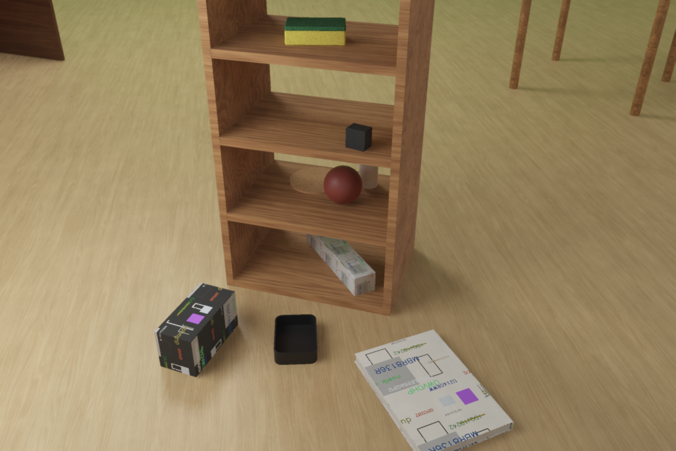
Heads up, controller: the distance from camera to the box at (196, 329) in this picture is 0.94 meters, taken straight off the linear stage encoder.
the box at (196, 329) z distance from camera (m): 0.94
